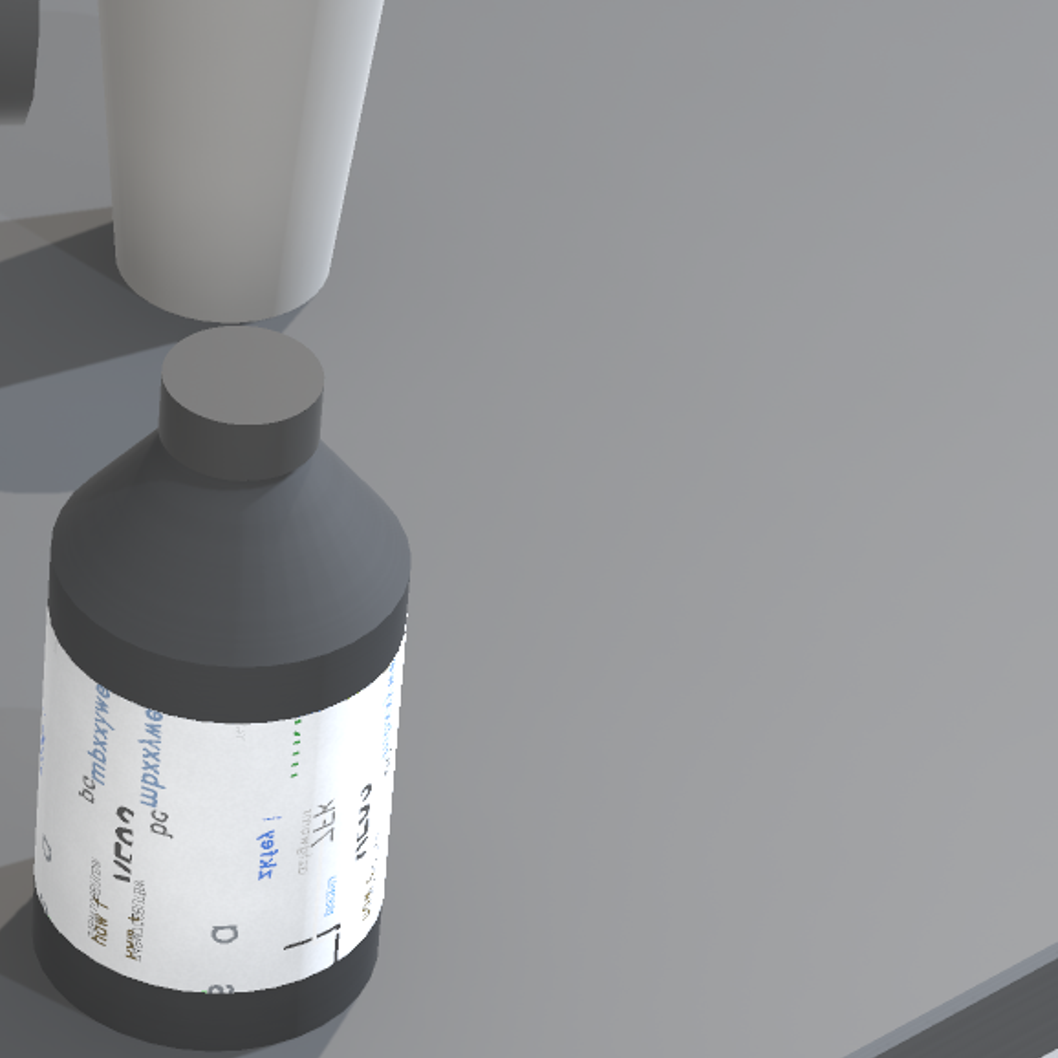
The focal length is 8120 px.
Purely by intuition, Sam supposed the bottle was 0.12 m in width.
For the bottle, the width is 0.07 m.
